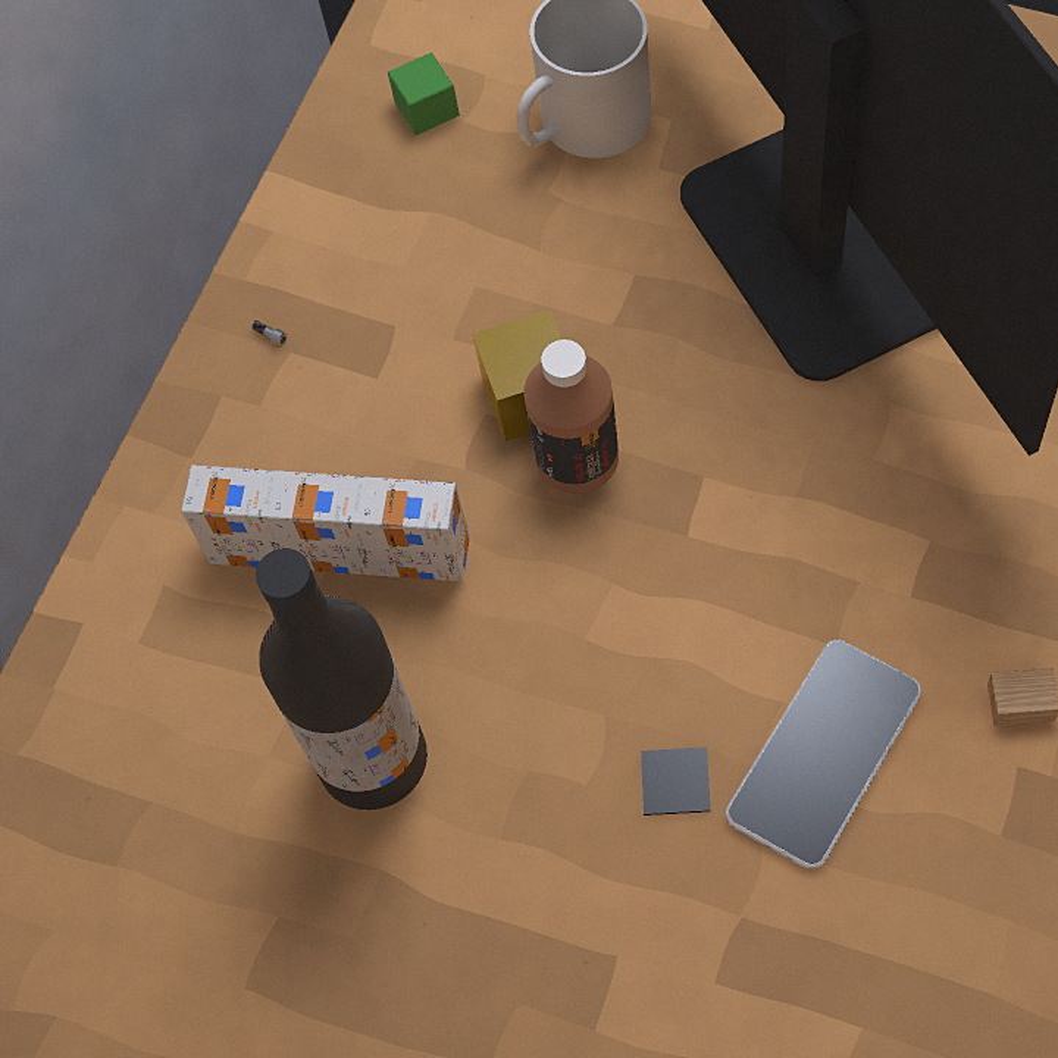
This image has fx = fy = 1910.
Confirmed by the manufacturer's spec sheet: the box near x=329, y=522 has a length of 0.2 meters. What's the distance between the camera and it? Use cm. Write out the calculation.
Actual size ≈ 20.0 cm, as given
Edge pixels: (182, 513), (468, 532)
Size in the image = sqrt((468 - 182)^2 + (532 - 513)^2) = 287 px
Distance = focal length * actual size / size in the image = 1910 * 20.0 / 287 = 133.1 cm
